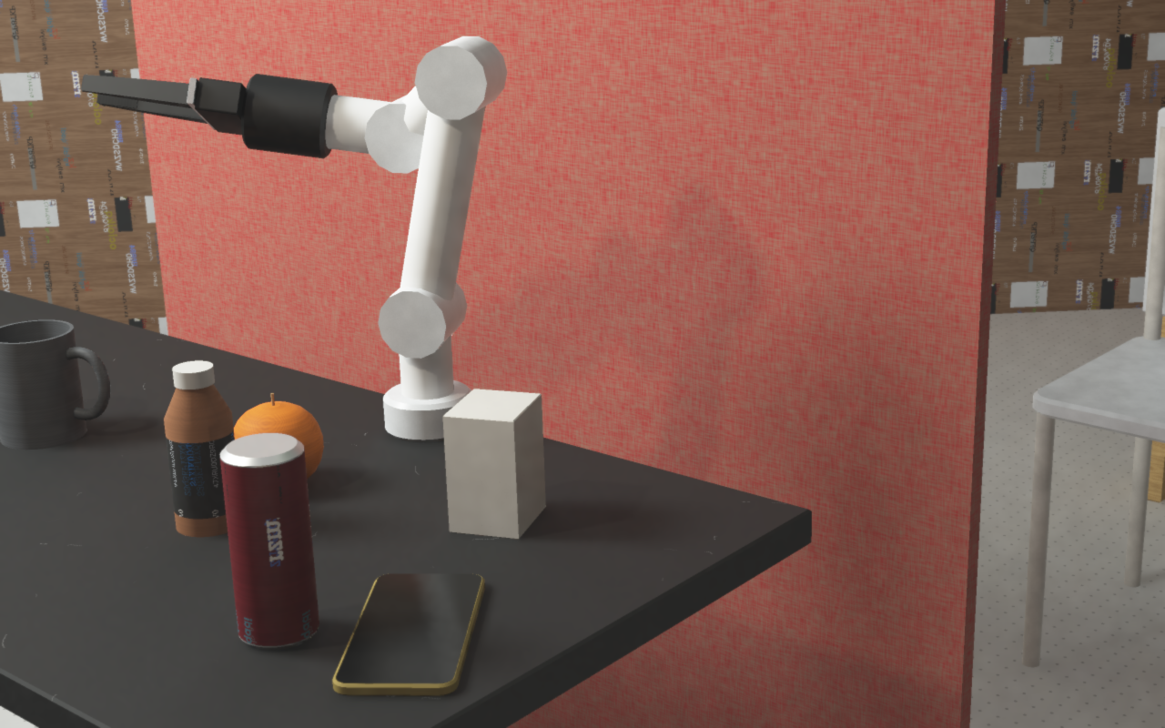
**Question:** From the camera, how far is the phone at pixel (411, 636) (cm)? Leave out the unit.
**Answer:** 105.1

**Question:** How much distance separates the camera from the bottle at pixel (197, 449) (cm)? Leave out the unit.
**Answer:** 121.3

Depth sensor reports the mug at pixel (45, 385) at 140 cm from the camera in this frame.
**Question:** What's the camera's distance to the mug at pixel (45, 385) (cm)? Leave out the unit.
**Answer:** 140

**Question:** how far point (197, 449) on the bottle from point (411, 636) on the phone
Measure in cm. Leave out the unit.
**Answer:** 26.2

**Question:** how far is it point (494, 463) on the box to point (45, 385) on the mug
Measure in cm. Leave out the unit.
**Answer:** 45.7

